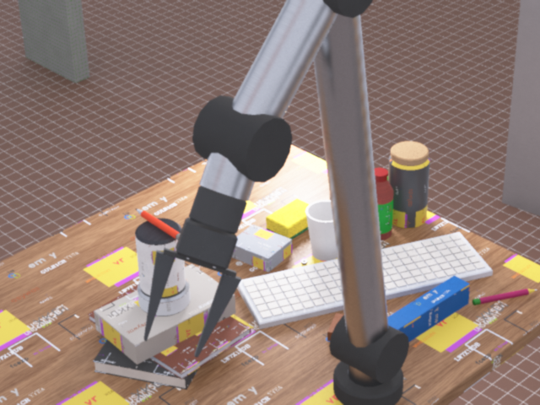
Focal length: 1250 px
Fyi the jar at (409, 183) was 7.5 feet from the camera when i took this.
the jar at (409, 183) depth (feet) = 7.5
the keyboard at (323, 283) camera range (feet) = 7.1
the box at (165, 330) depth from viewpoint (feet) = 6.5
